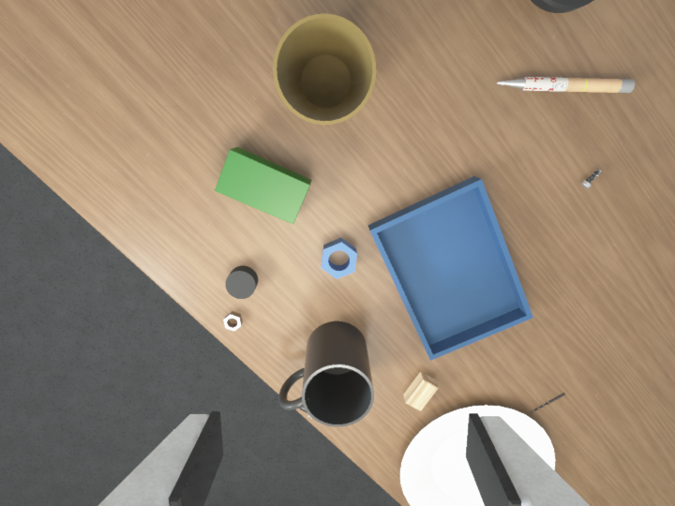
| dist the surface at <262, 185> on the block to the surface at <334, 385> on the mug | 26cm |
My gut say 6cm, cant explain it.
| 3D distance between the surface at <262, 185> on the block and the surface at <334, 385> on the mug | 26cm |
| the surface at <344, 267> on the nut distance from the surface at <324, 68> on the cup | 21cm |
